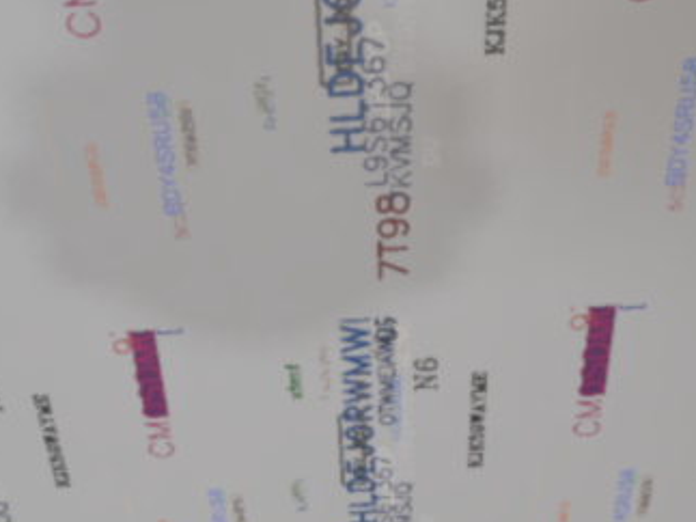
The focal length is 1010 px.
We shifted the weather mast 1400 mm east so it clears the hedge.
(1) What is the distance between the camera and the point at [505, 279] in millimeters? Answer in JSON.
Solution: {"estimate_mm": 249}
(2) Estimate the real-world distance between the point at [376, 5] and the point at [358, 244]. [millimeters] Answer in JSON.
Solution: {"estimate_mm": 56}
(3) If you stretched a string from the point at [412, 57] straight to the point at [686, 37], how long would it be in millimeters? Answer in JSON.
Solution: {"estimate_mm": 58}
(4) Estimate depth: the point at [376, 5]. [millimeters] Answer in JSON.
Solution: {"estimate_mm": 216}
